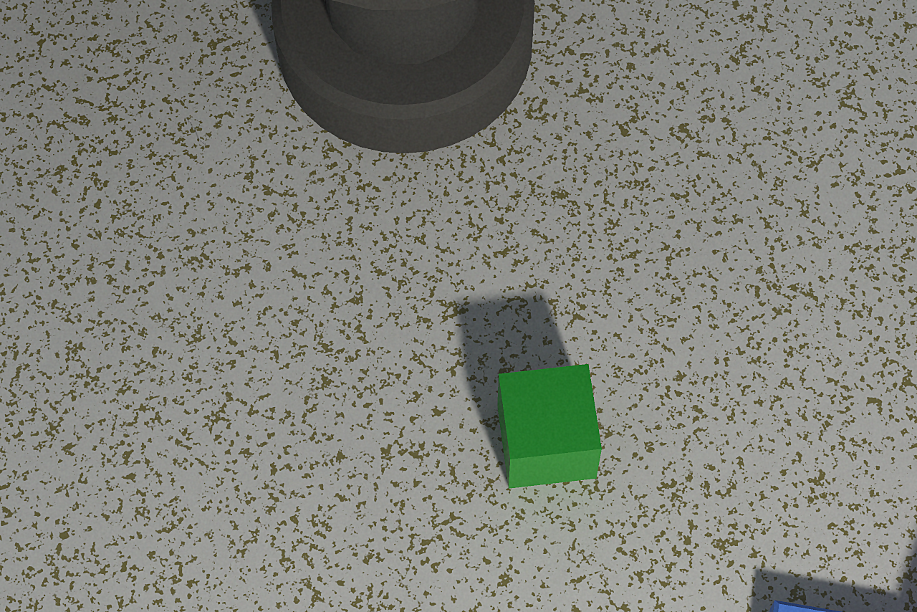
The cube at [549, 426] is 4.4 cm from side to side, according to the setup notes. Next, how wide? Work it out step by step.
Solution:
True span = 4.4 cm, as given
So the width is 4.4 cm.
